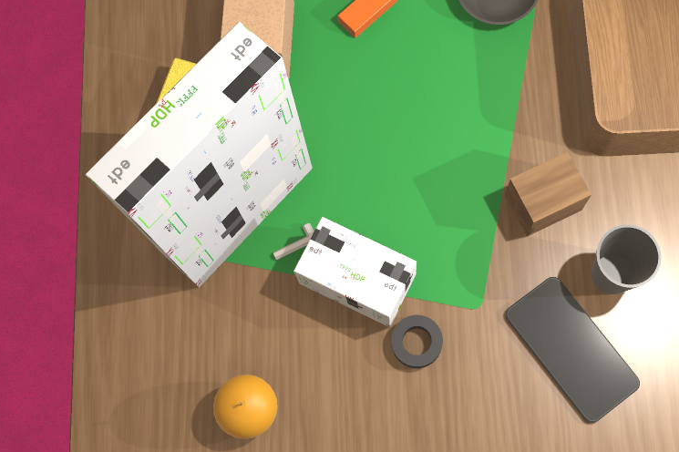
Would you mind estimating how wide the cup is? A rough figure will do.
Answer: 7 centimetres
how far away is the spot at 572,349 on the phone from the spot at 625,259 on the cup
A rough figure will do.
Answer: 12 centimetres
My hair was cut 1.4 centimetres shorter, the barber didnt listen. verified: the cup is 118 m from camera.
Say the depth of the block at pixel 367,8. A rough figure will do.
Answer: 125 centimetres
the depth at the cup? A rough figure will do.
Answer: I think there's been a mix-up: it looks like 118 centimetres, not 118 m.
